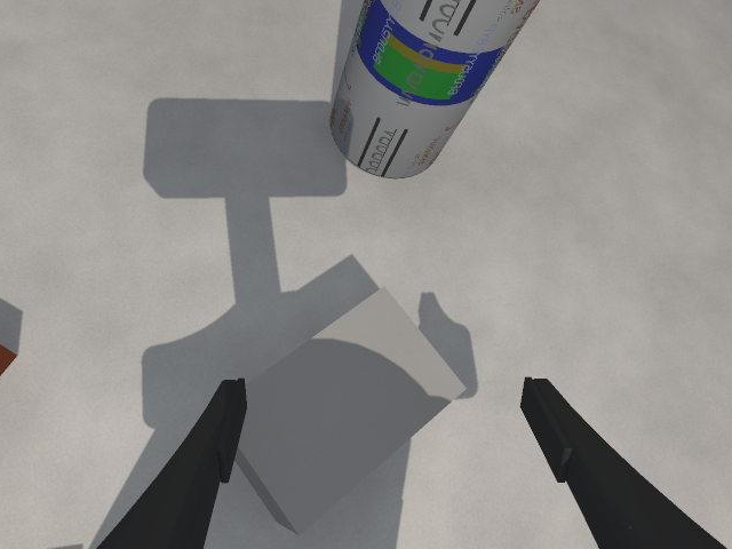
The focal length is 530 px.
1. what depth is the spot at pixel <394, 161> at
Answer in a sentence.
The distance from the camera to the spot at pixel <394, 161> is 222 mm.
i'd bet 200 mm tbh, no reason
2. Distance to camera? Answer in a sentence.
Relative to the camera, the spot at pixel <394, 161> sits at a depth of 222 mm.
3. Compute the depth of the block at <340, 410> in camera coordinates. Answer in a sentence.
The depth at the block at <340, 410> is 138 mm.
